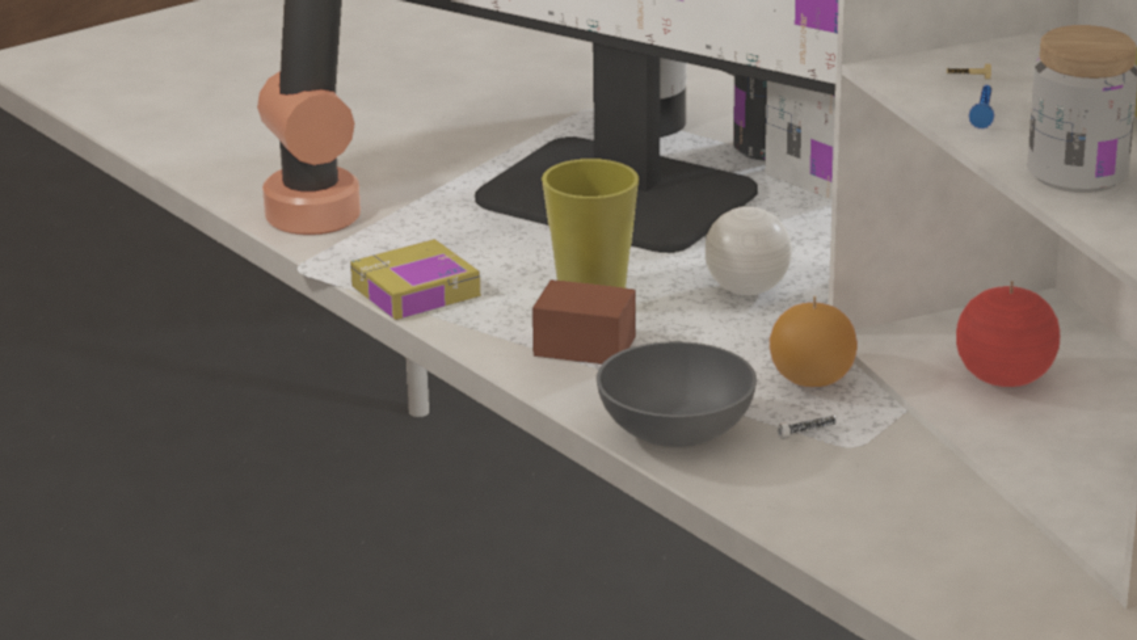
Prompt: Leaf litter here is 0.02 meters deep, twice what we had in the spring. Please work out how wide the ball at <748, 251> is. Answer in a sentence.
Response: The span of the ball at <748, 251> from edge to edge is 0.07 meters.

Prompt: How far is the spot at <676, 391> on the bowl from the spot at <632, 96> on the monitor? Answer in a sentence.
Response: The segment joining the spot at <676, 391> on the bowl and the spot at <632, 96> on the monitor has a length of 0.4 meters.

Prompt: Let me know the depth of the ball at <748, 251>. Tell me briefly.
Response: The depth at the ball at <748, 251> is 2.29 meters.

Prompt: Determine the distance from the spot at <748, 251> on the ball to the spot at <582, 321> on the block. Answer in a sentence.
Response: Between the spot at <748, 251> on the ball and the spot at <582, 321> on the block, the distance is 0.17 meters.

